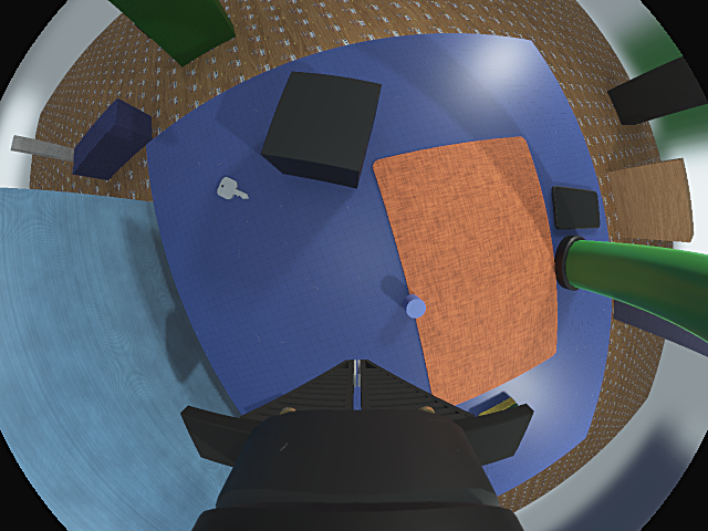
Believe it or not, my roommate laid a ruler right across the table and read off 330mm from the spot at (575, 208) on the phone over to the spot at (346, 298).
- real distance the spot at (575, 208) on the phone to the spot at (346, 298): 330mm
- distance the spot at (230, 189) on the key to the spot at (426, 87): 247mm
